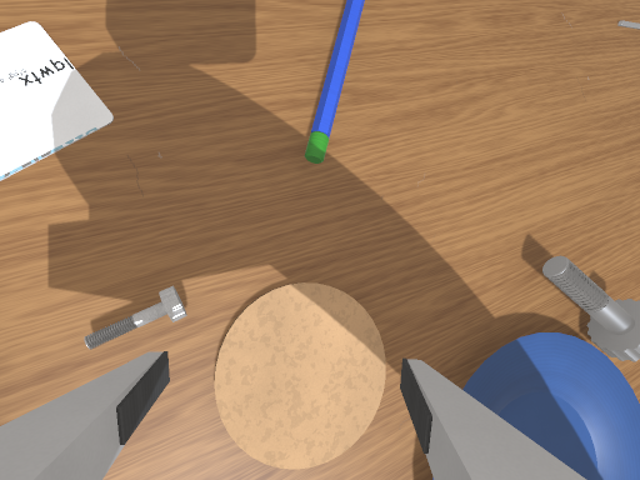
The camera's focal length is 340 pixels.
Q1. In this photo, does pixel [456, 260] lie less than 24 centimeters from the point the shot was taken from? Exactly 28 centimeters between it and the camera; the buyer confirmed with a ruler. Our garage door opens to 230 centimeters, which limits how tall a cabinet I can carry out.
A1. No.

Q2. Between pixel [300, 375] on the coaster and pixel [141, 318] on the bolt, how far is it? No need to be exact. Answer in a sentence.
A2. From pixel [141, 318] on the bolt to pixel [300, 375] on the coaster it is 10 centimeters.

